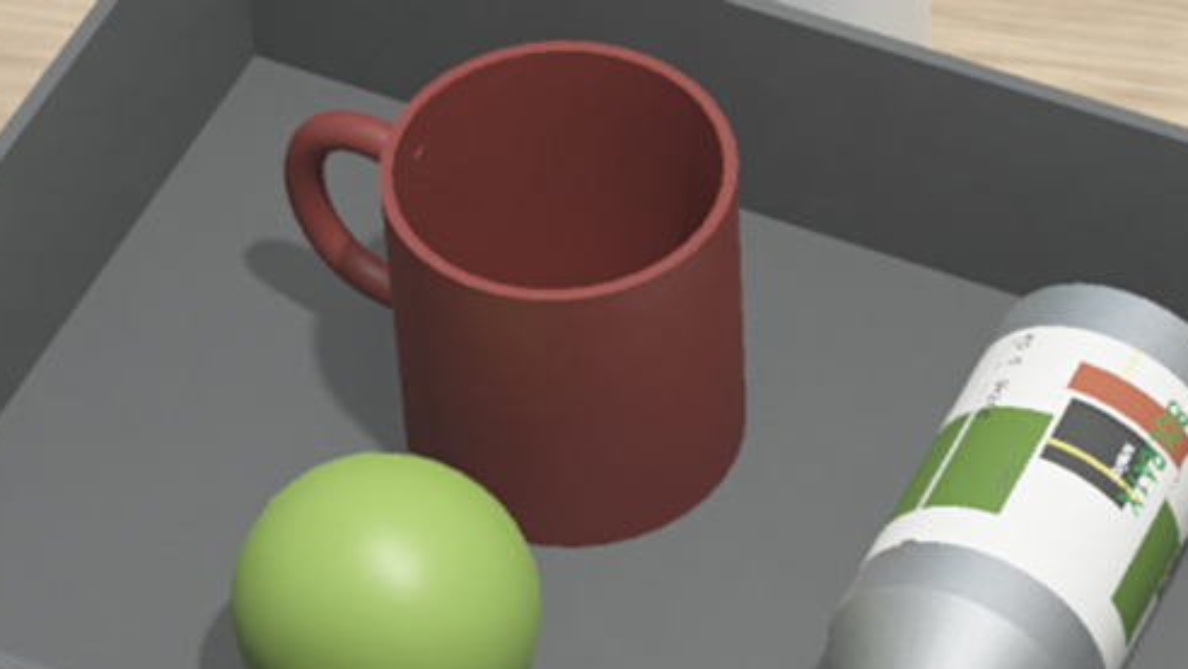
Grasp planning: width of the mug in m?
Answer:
0.09
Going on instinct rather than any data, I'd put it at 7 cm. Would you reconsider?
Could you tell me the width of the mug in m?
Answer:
0.09
